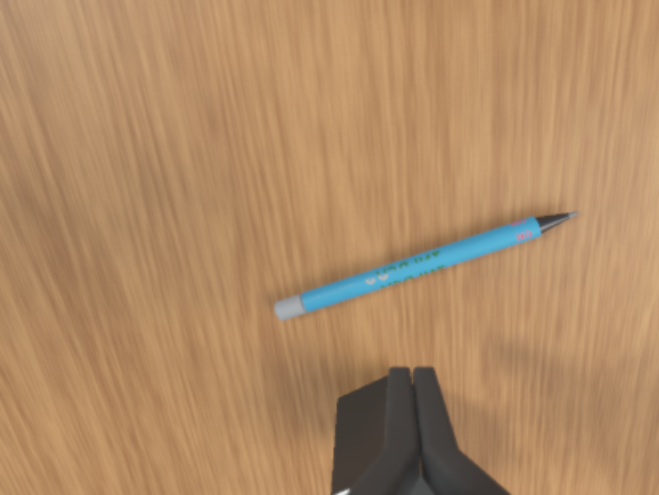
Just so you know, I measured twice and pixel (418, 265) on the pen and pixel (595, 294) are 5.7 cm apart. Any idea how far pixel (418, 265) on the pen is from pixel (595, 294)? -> As the crow flies, pixel (418, 265) on the pen to pixel (595, 294) is 5.7 cm.
